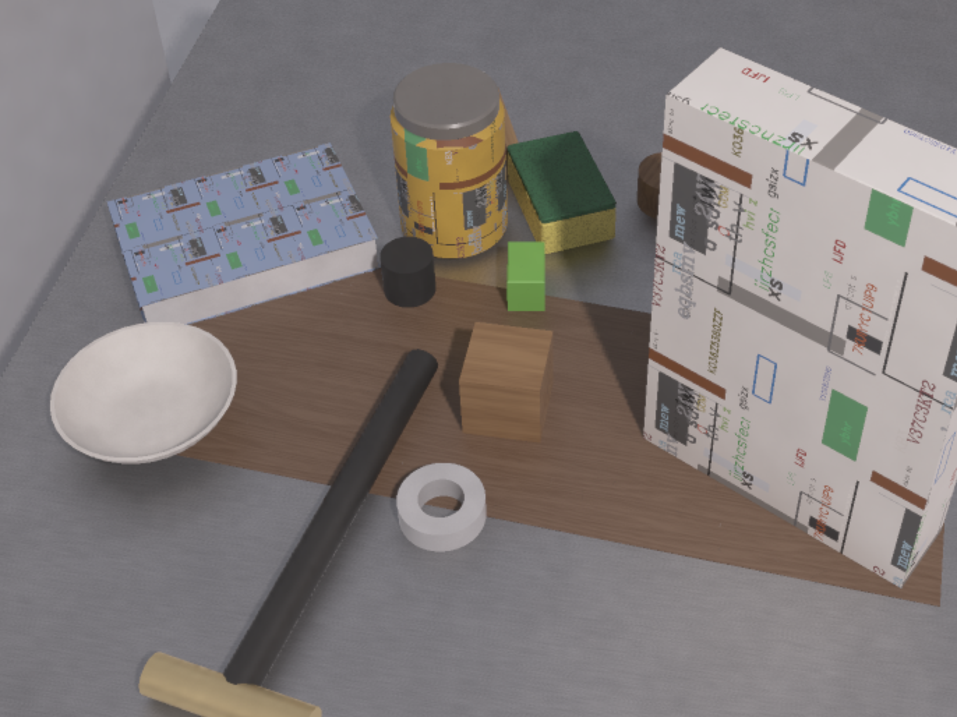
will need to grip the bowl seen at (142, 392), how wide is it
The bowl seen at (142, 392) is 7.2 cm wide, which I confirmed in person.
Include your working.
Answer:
Real span ≈ 7.2 cm (given)
No estimate is needed, so the answer is 7.2 cm.
